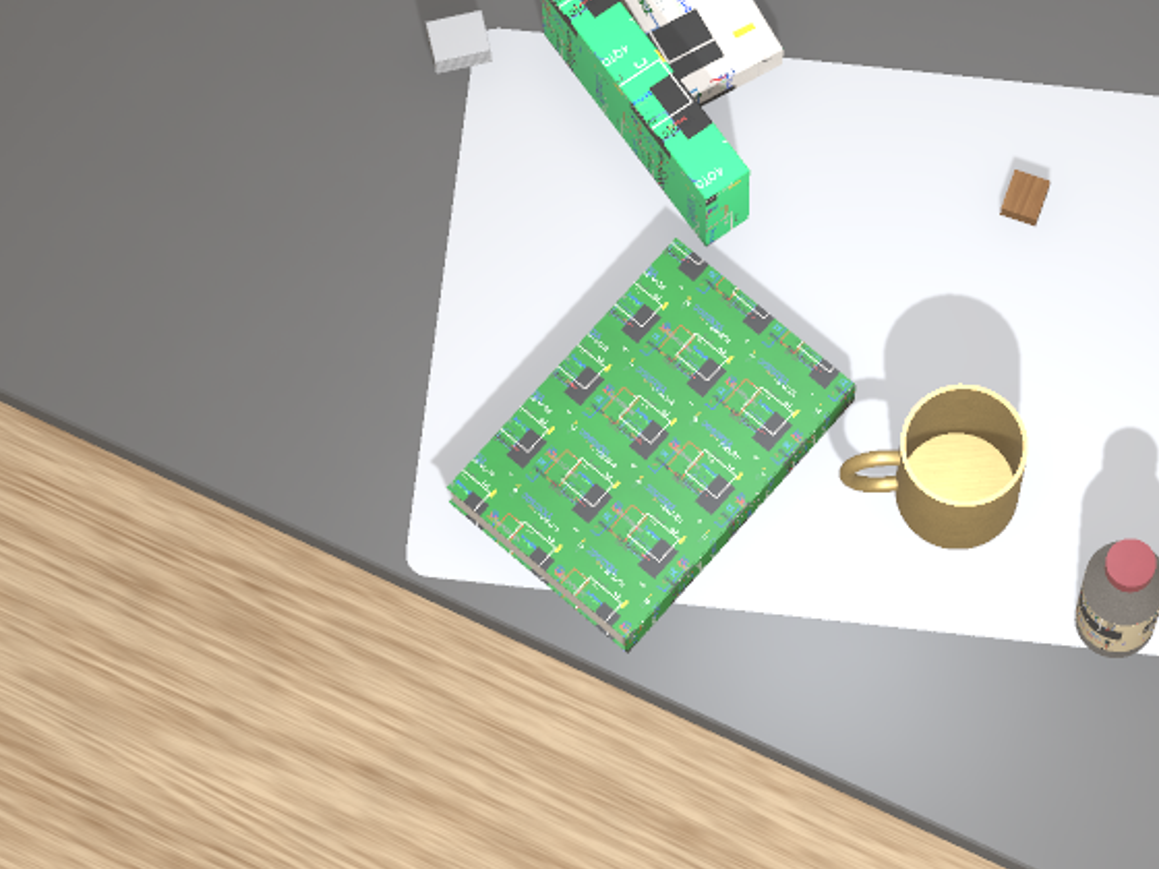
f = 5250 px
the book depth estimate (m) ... 3.28
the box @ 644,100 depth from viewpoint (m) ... 3.29
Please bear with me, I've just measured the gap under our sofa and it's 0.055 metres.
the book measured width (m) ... 0.15
